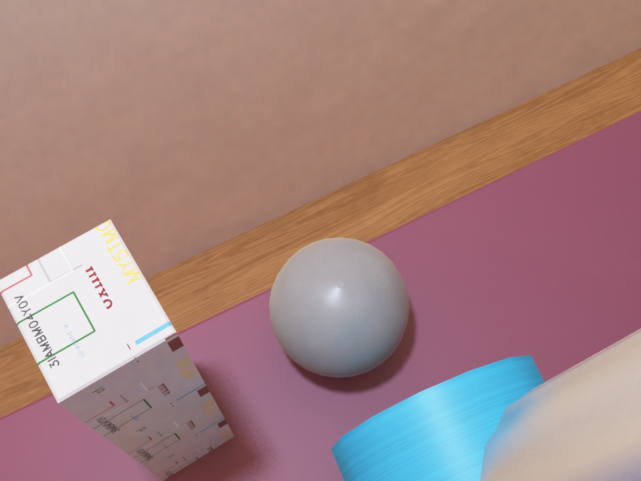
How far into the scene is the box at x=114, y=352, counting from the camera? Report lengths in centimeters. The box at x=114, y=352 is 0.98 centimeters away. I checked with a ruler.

That 0.98 centimeters doesn't fit this picture. I'd estimate 26.6 centimeters.

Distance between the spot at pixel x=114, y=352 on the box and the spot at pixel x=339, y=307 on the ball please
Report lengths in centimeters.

14.8 centimeters.

